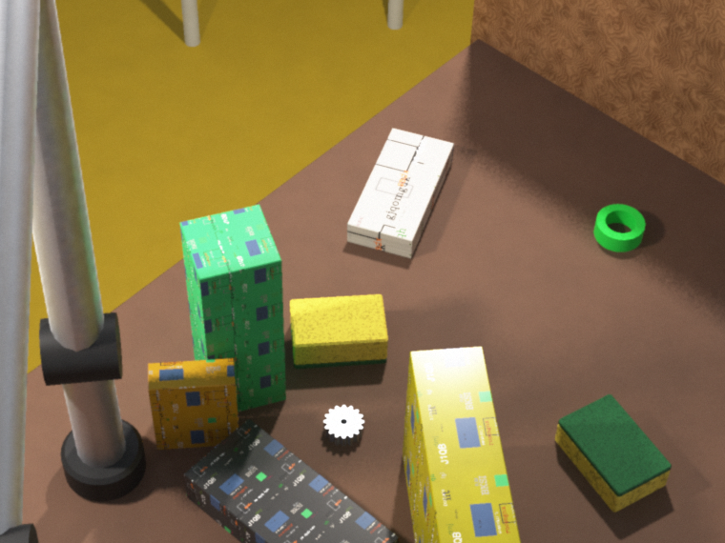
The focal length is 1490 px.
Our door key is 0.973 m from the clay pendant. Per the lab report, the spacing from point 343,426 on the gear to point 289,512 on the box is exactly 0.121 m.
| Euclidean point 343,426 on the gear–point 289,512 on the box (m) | 0.121 |
